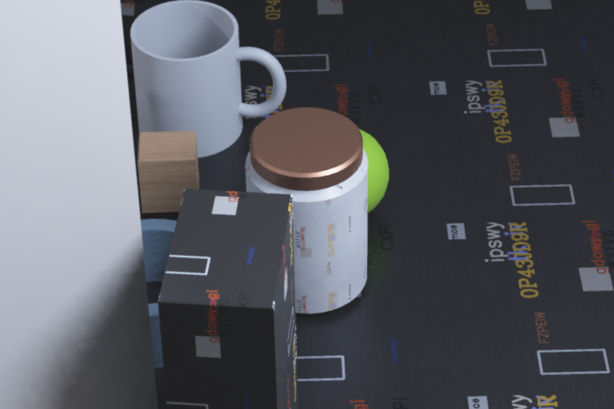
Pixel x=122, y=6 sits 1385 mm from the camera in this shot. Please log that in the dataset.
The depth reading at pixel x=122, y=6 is 1385 mm.
